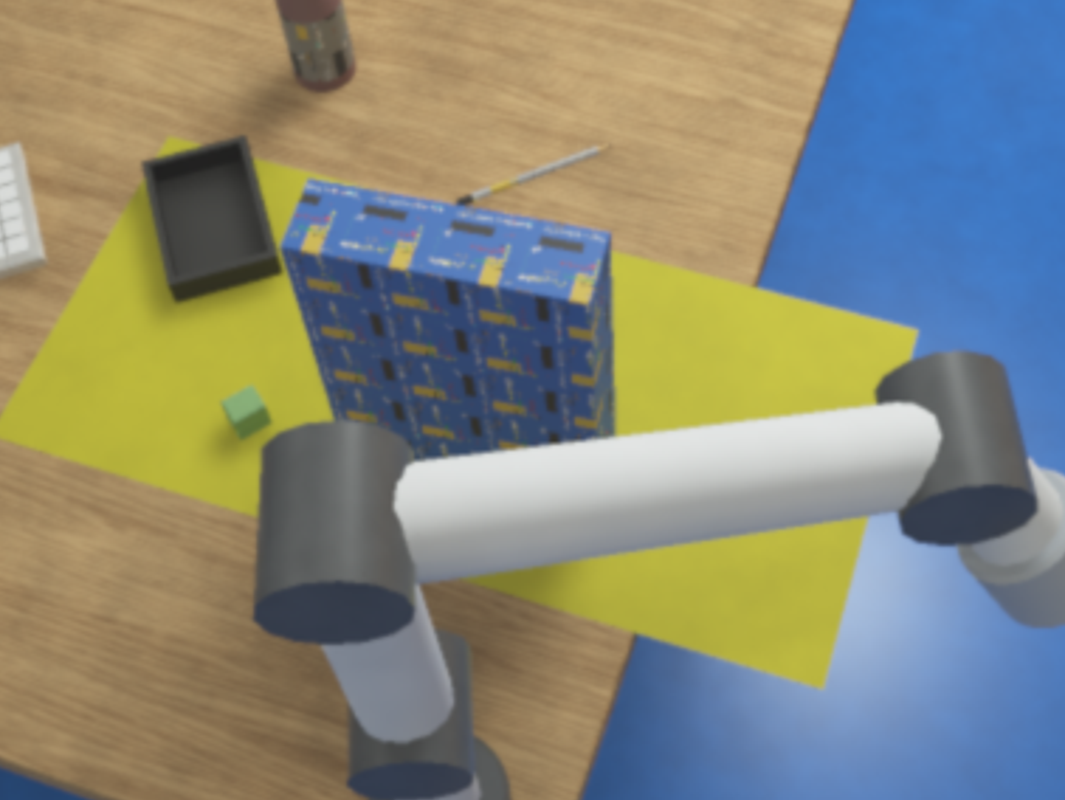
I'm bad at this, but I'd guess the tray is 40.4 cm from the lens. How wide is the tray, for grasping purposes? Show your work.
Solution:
Distance ≈ 139.3 cm
Edges: (157, 233), (263, 204)
Size in pixels = sqrt((263 - 157)^2 + (233 - 204)^2) = 110 px
Focal length ≈ 1650 px
True size = distance * size in pixels / focal length = 139.3 * 110 / 1650 = 9.3 cm
